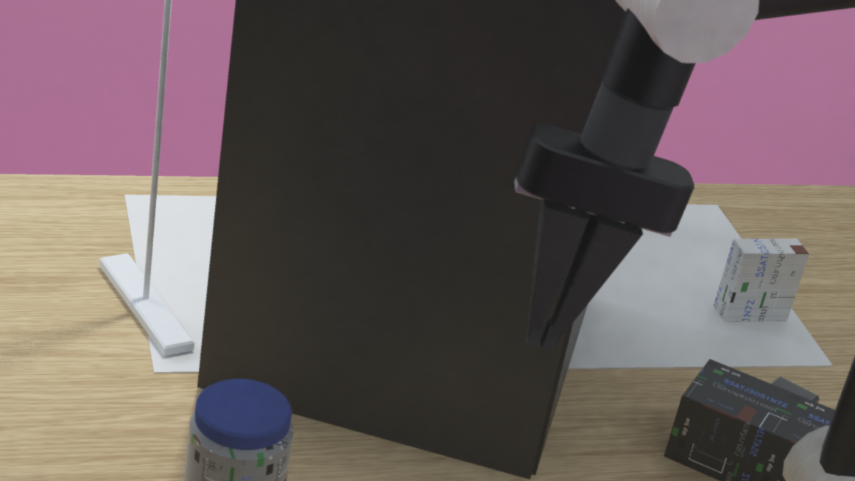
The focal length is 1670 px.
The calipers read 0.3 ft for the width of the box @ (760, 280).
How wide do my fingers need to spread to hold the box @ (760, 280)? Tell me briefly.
0.3 ft wide.
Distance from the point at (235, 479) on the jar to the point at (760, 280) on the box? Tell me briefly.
It comes to 2.6 ft.
